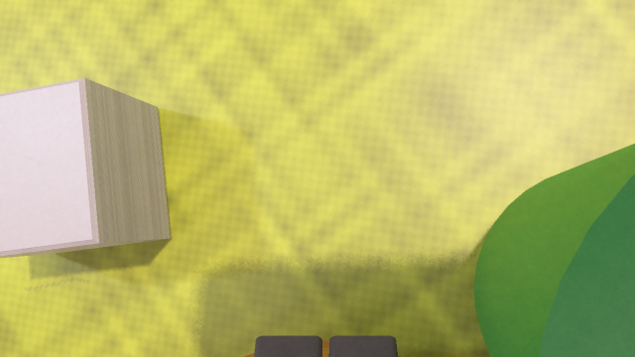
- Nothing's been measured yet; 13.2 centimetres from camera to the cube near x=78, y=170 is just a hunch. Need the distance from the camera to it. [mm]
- About 104 mm from the camera.
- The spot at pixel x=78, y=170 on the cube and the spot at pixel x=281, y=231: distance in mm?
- It comes to 42 mm.
